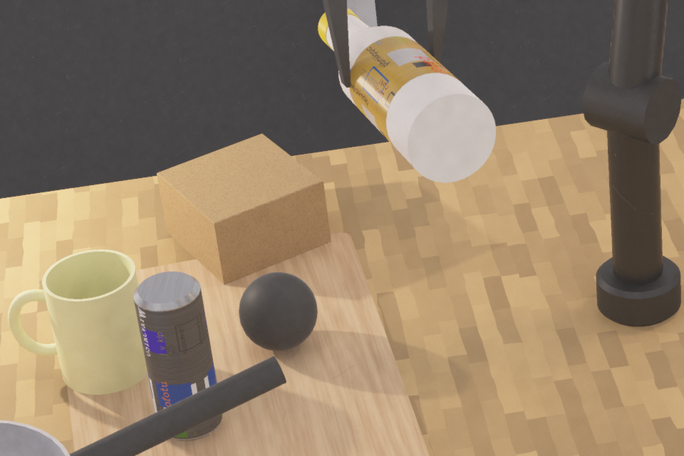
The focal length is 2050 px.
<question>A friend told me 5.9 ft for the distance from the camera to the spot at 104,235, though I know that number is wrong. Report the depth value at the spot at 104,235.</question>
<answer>6.4 ft</answer>
